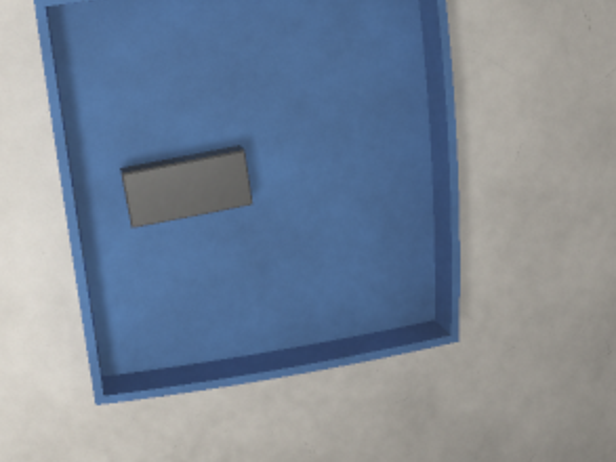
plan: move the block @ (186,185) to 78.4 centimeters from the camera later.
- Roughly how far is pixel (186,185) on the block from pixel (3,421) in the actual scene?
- 18 centimeters
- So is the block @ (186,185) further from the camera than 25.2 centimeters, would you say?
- yep
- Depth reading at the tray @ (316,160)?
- 43.3 centimeters
